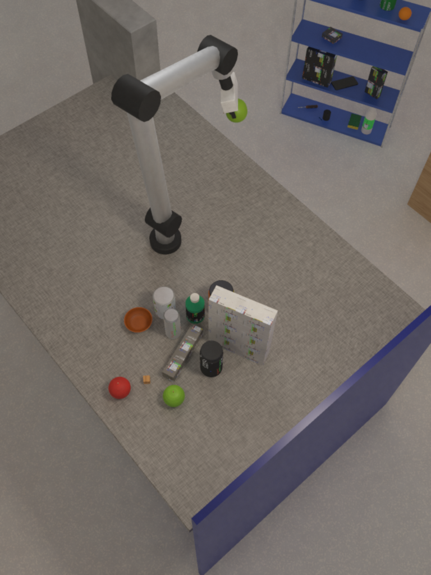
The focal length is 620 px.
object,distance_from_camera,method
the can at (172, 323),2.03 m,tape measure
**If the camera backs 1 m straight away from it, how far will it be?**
It works out to 3.03 m.

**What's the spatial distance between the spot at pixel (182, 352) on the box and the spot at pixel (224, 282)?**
I get 0.27 m.

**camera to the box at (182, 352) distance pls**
The camera is 2.07 m from the box at (182, 352).

